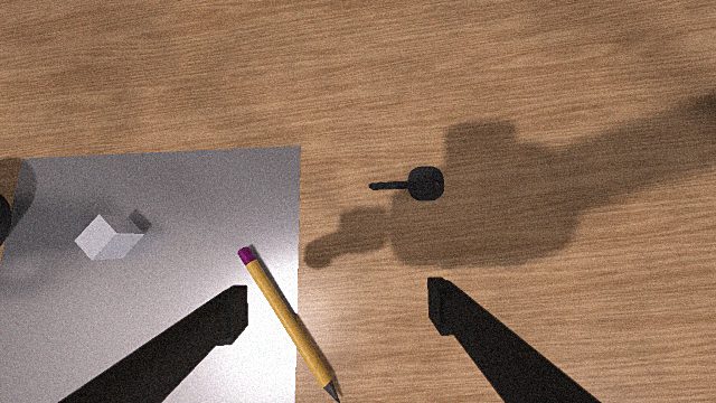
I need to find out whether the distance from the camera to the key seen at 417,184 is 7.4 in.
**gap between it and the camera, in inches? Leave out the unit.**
7.8

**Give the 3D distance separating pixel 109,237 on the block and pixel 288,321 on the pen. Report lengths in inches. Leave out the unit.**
5.9

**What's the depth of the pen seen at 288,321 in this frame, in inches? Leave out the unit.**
7.2

